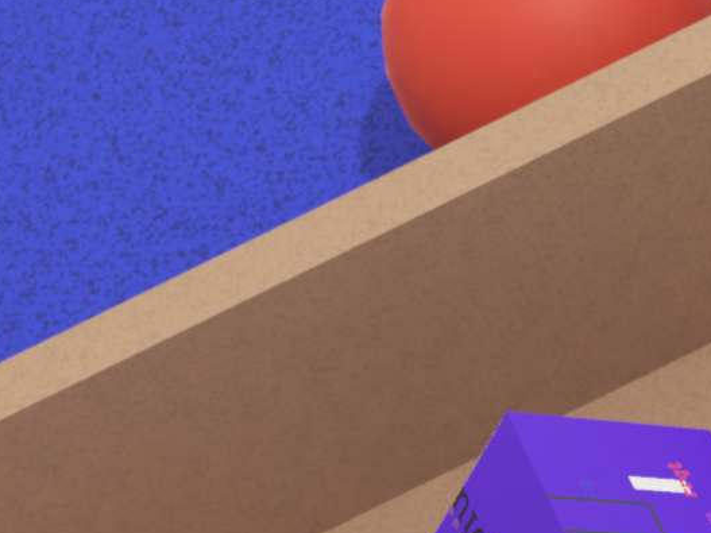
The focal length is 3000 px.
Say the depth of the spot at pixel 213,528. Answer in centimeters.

Around 59.9 centimetres.

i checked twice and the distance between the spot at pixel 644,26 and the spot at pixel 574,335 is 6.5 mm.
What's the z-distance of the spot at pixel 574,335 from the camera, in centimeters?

Around 59.3 centimetres.

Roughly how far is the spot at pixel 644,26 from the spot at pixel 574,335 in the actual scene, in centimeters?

Roughly 6.5 centimetres. The 6.5 mm figure must have the wrong number or unit.

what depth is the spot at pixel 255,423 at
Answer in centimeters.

Around 58.2 centimetres.

